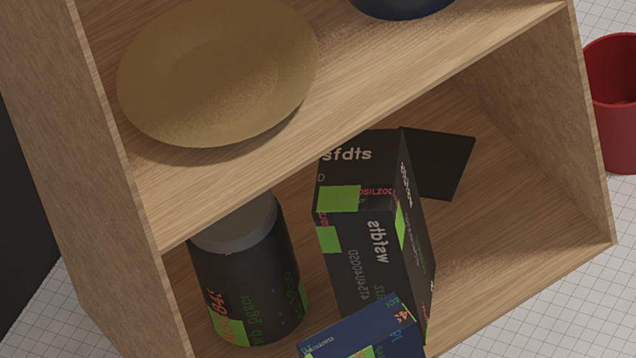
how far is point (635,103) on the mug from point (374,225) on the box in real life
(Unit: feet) roughly 0.9 feet
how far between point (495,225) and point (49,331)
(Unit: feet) roughly 1.3 feet
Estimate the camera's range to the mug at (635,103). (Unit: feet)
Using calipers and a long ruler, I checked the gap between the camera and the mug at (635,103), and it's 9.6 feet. 9.6 feet
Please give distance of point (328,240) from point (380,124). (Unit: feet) roughly 0.9 feet
